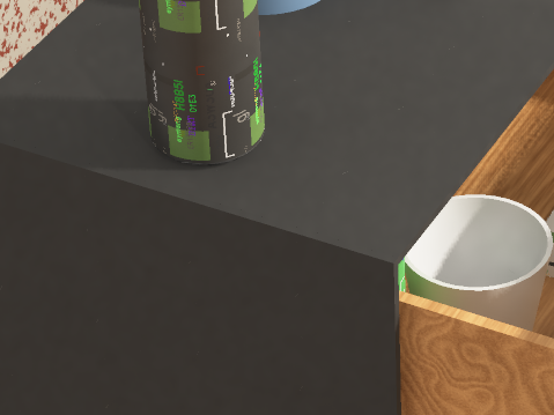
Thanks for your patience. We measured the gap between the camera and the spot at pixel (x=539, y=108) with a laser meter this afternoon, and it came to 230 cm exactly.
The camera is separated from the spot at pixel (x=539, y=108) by 230 cm.
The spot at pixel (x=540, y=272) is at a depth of 197 cm.
